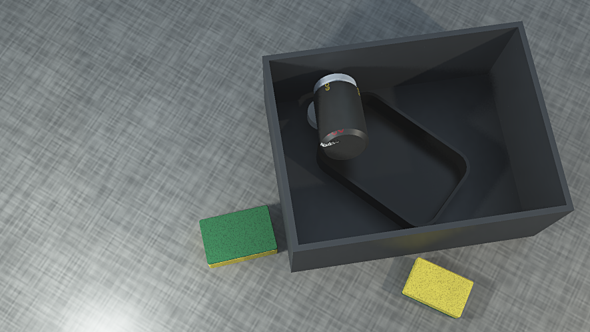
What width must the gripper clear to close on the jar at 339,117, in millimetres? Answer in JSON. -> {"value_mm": 72}
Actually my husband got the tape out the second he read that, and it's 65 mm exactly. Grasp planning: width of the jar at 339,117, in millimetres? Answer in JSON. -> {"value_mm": 65}
